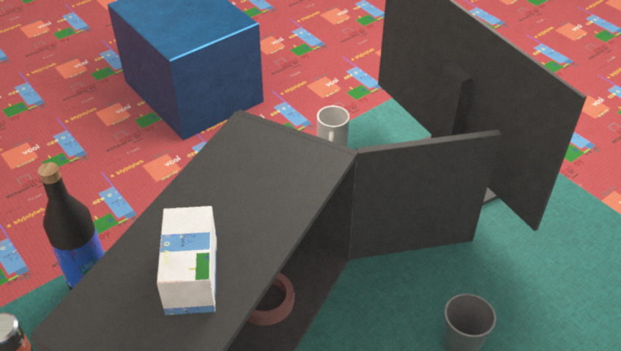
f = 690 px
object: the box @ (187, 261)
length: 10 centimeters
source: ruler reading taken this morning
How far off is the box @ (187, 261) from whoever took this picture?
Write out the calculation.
Physical size ≈ 10.0 cm (as stated)
Opposite edges: (185, 313), (187, 208)
Size in the image = √((187 − 185)² + (313 − 208)²) = 105 px
Depth = focal length × physical size / size in the image = 690 × 10.0 / 105 = 65.7 cm
